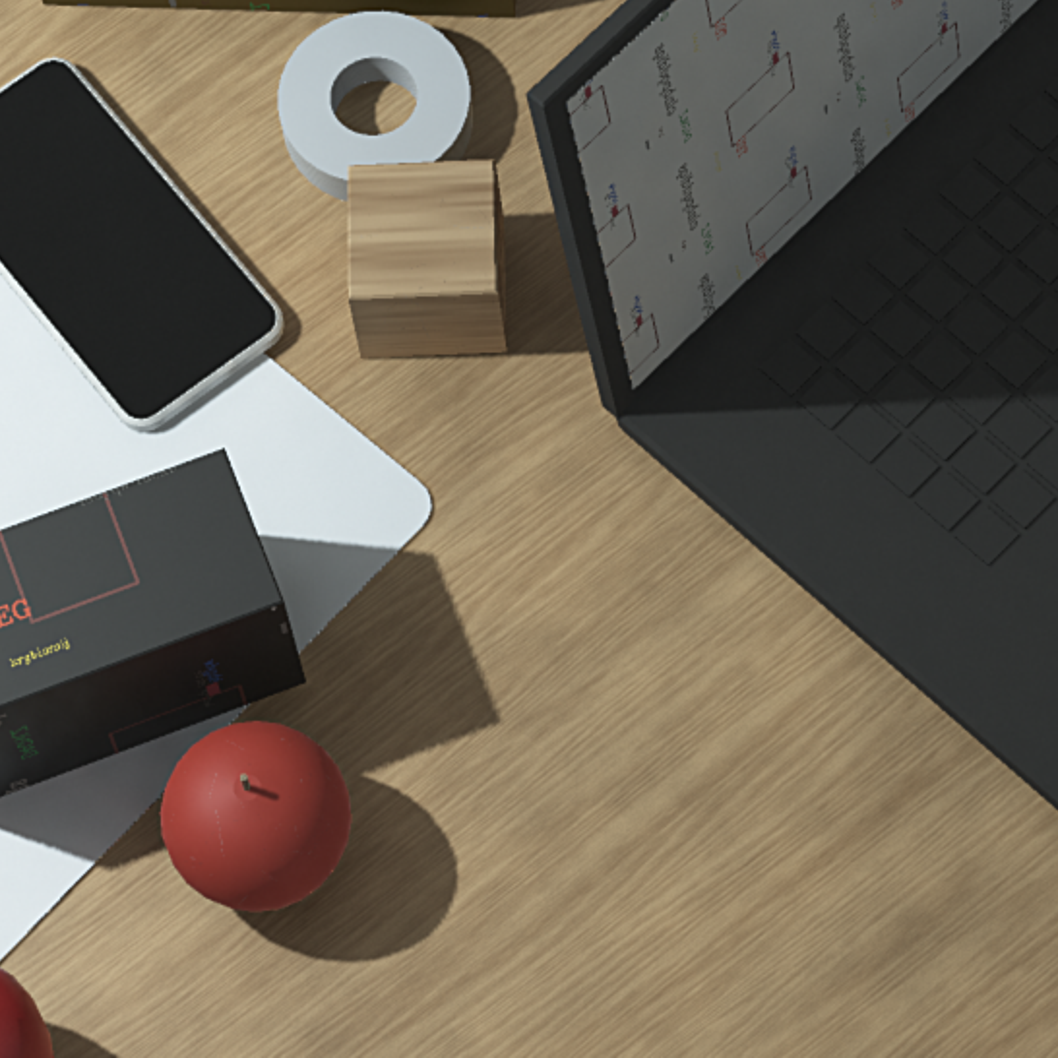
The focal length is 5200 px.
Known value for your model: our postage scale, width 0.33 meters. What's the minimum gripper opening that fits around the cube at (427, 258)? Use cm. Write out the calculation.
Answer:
Depth ~ 183.1 cm
Edge pixels: (349, 262), (504, 255)
Size in the image = sqrt((504 - 349)**2 + (262 - 255)**2) = 155 px
Actual size = depth * size in the image / focal length = 183.1 * 155 / 5200 = 5.5 cm
